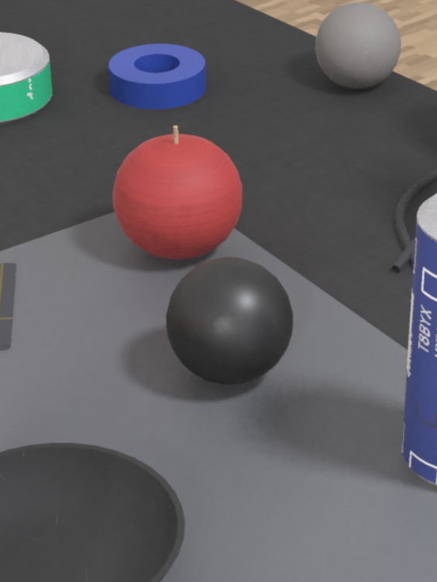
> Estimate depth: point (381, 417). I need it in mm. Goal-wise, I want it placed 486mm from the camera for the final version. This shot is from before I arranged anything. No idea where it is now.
738mm
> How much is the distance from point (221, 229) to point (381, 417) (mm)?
159mm
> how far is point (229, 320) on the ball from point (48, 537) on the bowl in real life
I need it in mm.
136mm
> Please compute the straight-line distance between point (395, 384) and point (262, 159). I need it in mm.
254mm
